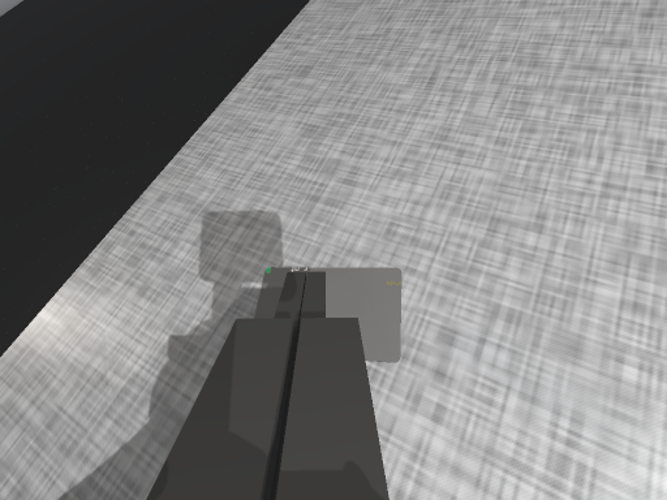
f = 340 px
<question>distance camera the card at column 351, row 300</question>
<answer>19.6 cm</answer>
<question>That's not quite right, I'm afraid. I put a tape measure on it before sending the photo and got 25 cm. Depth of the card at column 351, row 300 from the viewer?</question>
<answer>25 cm</answer>
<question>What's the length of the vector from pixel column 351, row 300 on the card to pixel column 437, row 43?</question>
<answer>31.7 cm</answer>
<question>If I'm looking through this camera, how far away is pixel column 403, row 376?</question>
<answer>21.7 cm</answer>
